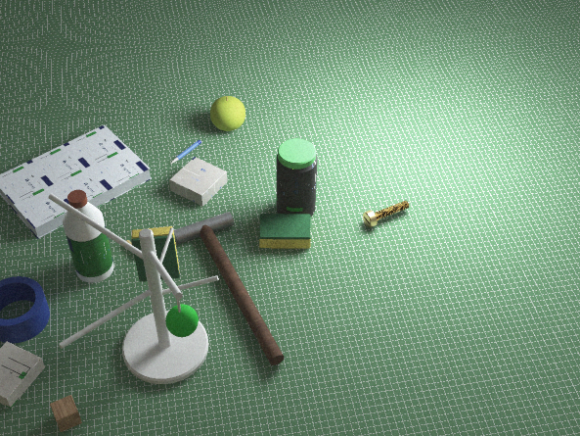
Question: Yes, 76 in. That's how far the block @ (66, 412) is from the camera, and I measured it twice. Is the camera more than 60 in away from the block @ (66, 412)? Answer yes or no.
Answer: yes

